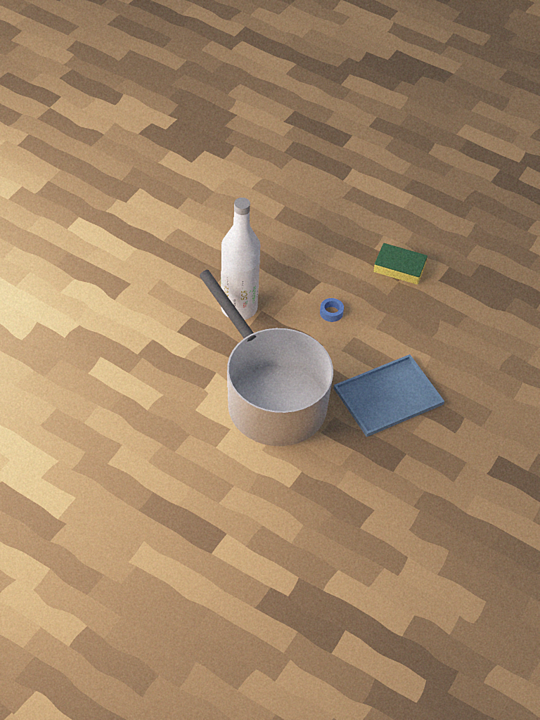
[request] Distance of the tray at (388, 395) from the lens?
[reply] 2.48 m
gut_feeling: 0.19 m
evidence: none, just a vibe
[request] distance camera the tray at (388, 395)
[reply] 2.48 m
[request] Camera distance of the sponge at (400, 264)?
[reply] 2.66 m
